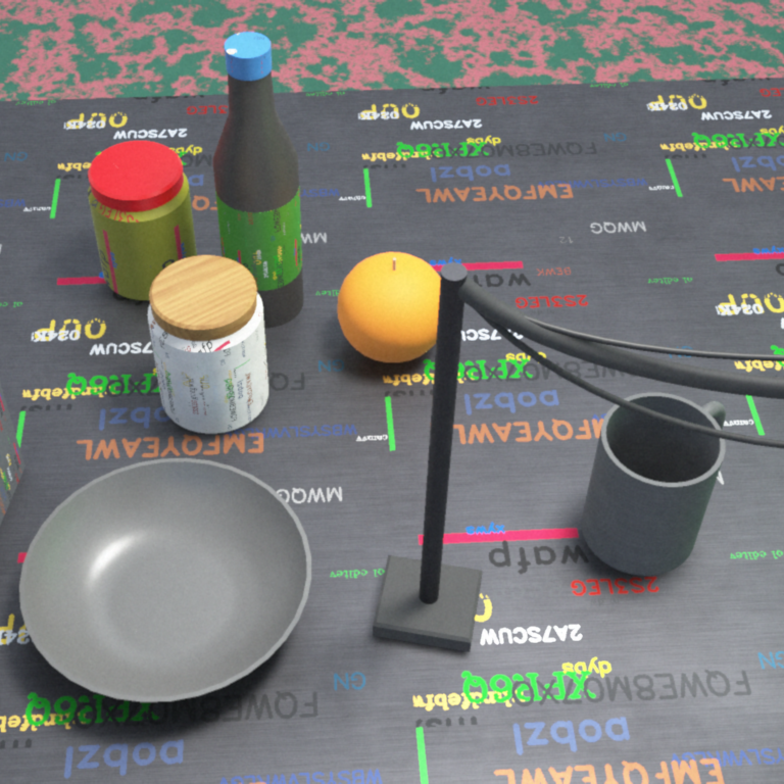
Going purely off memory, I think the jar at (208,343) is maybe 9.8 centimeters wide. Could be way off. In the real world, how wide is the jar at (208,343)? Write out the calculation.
Distance ≈ 87.9 cm
Endpoints: (153, 348), (264, 339)
Apparent size = sqrt((264 - 153)^2 + (348 - 339)^2) = 111 px
Focal length ≈ 1300 px
Physical size = distance * apparent size / focal length = 87.9 * 111 / 1300 = 7.5 cm
